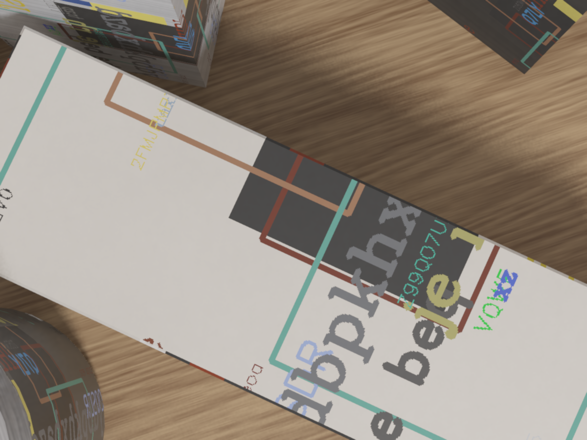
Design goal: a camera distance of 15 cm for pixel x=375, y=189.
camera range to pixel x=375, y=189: 31.5 cm
